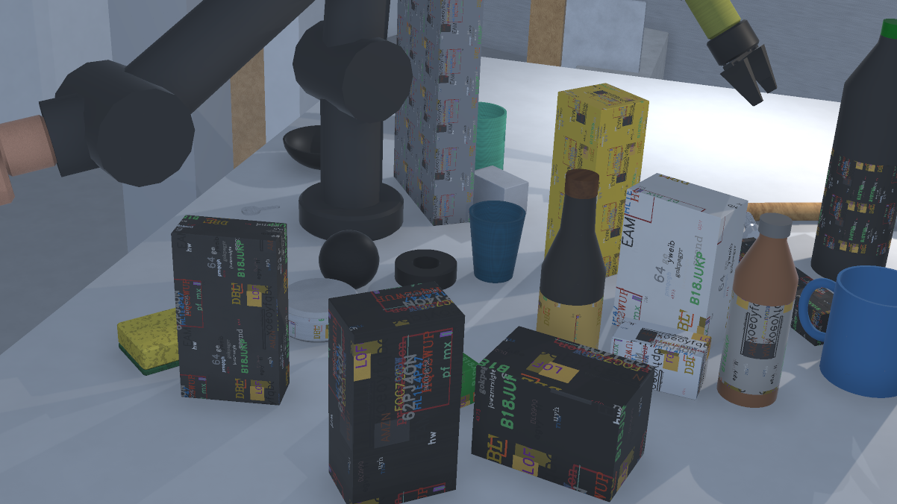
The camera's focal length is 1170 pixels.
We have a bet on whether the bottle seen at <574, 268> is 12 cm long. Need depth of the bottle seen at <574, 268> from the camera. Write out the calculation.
Actual size ≈ 15.9 cm
Edge pixels: (566, 339), (584, 169)
Size in the image = √((584 - 566)² + (339 - 169)²) = 171 px
Distance from the camera = focal length × actual size / size in the image = 1170 × 15.9 / 171 = 108.8 cm
